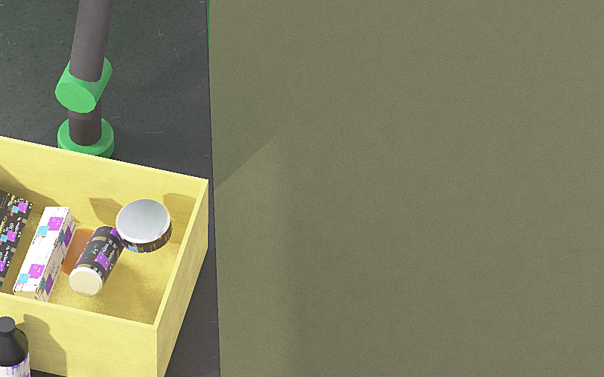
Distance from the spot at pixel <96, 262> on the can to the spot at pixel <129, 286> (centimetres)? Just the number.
17

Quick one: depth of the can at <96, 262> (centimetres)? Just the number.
499

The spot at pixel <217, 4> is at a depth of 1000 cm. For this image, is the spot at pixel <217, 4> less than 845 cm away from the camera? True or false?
False.

